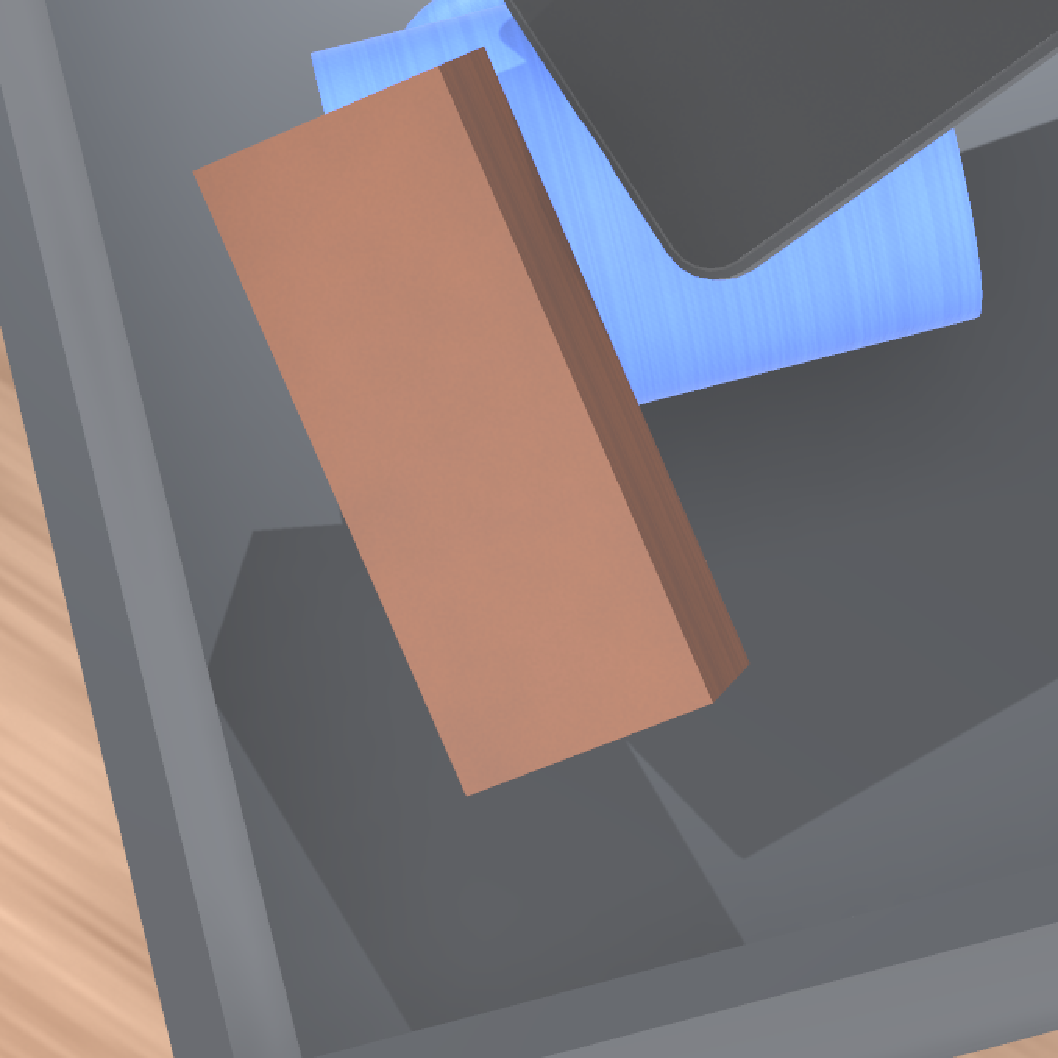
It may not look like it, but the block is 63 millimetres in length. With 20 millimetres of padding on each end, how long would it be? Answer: 103 millimetres
